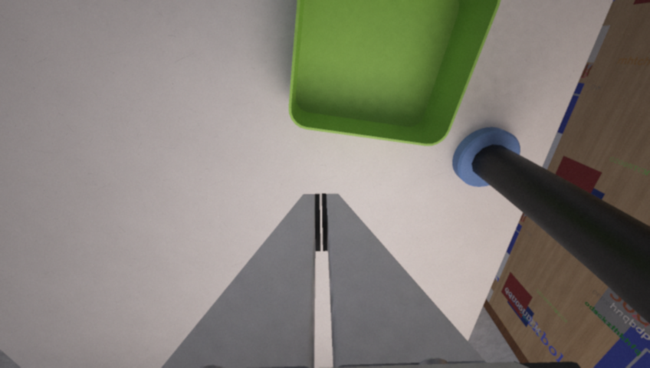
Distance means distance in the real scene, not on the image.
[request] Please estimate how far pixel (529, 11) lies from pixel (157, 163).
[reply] 52.6 cm
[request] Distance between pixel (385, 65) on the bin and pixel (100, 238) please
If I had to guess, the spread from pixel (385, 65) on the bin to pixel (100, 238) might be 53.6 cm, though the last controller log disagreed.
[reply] 53.9 cm
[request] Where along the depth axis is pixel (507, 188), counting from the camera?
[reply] 29.8 cm
